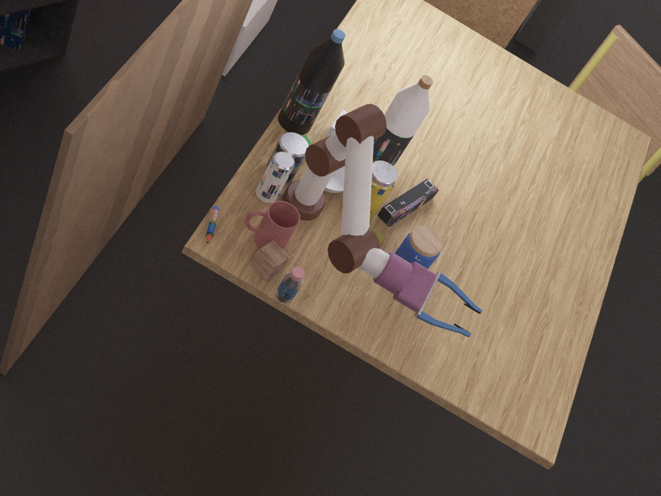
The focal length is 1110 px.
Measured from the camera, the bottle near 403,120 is 2.61 m away.
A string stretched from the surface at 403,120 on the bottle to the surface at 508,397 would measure 0.69 m.
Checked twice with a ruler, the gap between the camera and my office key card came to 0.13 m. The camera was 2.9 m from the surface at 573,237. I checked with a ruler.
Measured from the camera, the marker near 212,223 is 2.47 m away.
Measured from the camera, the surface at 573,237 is 2.9 m away.
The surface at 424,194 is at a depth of 2.74 m.
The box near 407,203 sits 2.7 m from the camera.
